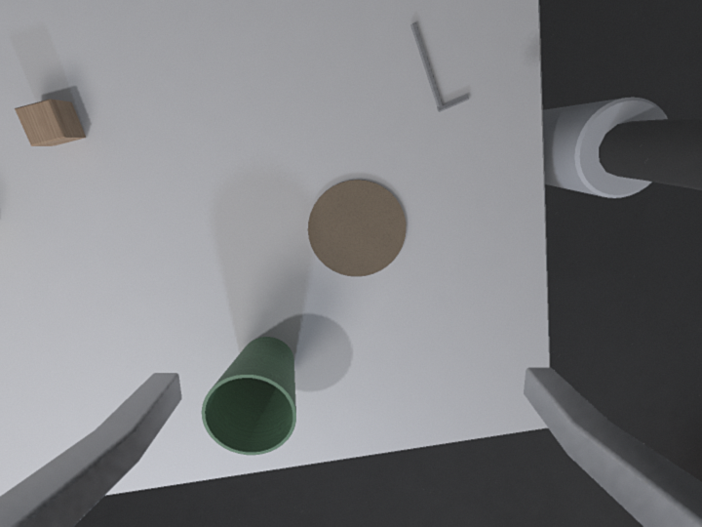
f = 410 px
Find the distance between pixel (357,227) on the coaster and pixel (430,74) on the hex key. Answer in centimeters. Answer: 15.5 cm
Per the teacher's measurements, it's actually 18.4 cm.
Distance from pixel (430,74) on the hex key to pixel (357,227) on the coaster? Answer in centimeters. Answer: 18.4 cm
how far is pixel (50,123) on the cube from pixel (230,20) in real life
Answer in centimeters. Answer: 21.1 cm
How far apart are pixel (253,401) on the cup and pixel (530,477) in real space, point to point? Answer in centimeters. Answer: 170.6 cm
